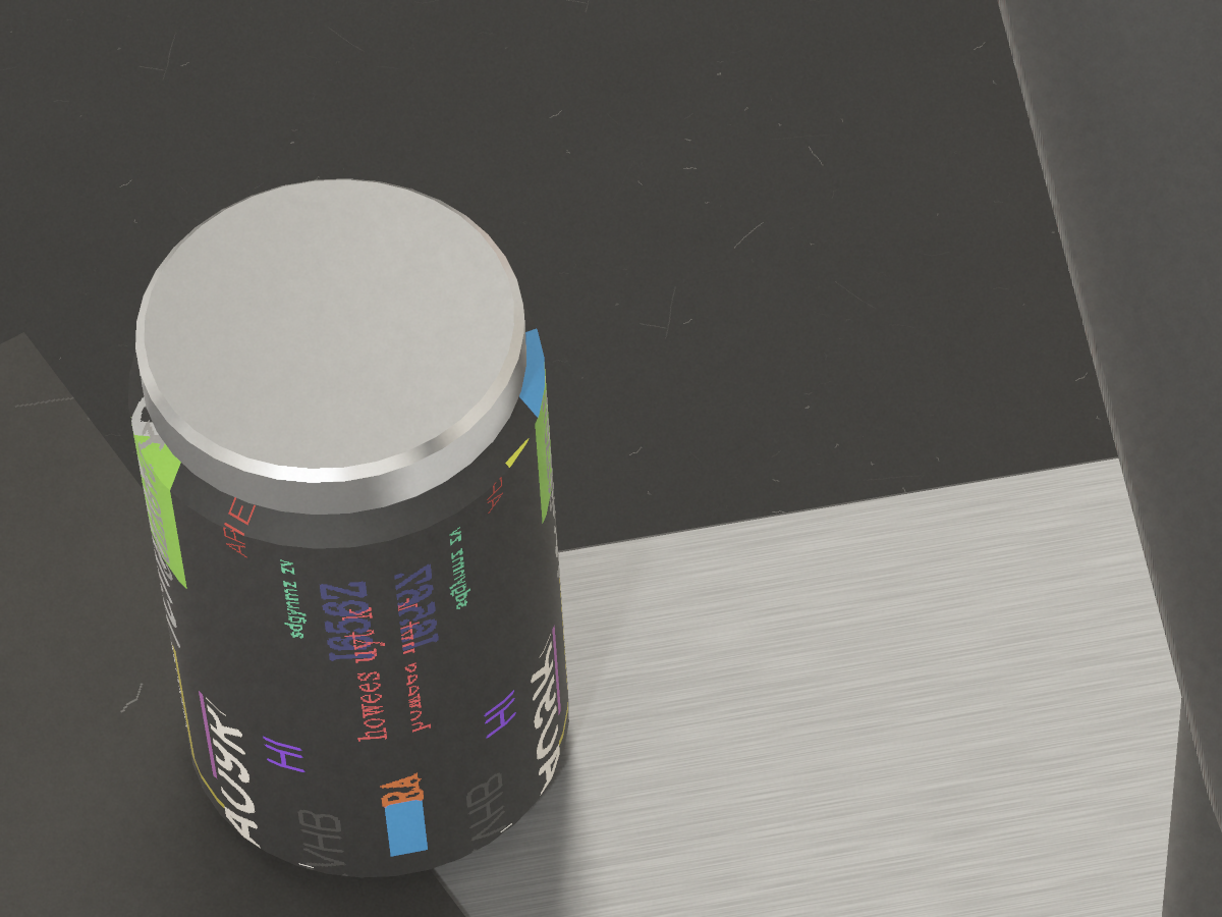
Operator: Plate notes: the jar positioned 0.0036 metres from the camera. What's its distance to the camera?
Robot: Roughly 1.036 metres. The 0.0036 metres figure must have the wrong number or unit.
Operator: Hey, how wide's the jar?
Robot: ~0.087 metres
